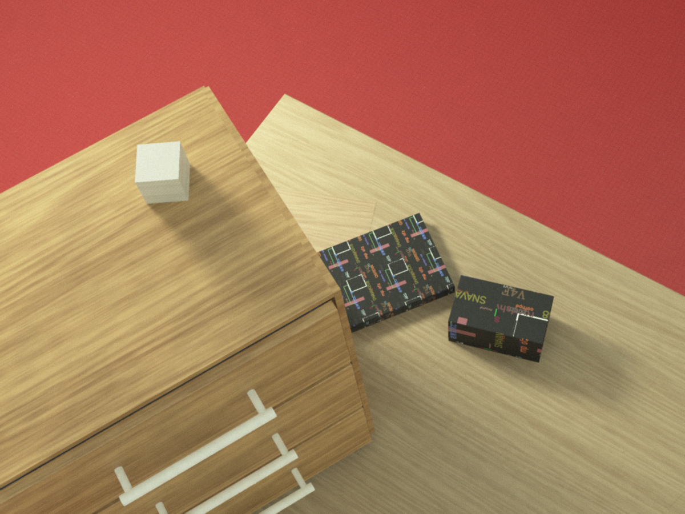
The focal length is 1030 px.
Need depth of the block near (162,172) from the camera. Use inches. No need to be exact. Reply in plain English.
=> Depth: 39 inches.
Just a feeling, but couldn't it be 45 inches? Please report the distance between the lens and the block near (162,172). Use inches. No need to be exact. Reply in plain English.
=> Roughly 39 inches.
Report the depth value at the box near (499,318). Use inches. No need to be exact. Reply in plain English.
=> Around 53 inches.
